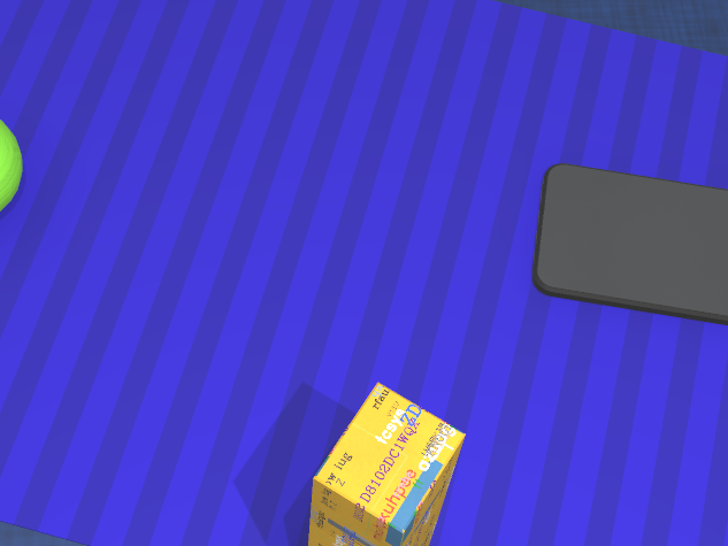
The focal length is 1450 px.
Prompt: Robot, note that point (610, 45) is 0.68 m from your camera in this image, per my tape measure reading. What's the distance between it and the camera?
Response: Along the camera's viewing axis, point (610, 45) is 0.68 m out.

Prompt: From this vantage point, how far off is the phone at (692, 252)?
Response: The phone at (692, 252) has a depth from the camera of 0.624 m.

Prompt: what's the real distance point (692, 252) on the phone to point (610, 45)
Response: Point (692, 252) on the phone and point (610, 45) are 0.116 m apart.

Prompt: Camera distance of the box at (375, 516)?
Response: The depth of the box at (375, 516) is 0.404 m.

